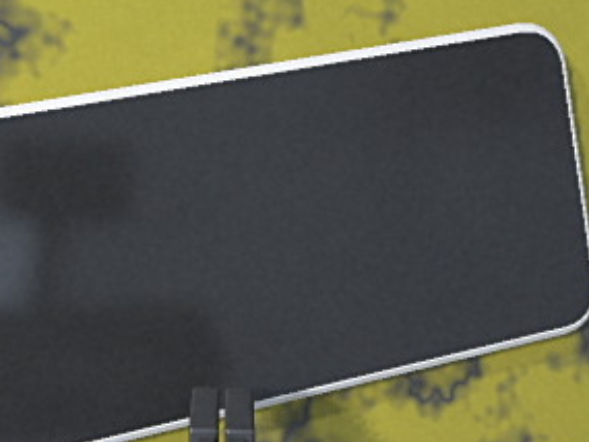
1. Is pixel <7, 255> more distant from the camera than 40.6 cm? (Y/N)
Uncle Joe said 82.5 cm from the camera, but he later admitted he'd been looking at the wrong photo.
N
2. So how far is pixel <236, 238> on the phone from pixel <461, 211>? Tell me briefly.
4.8 cm
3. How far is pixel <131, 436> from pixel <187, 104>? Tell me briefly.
The distance is about 6.6 cm.
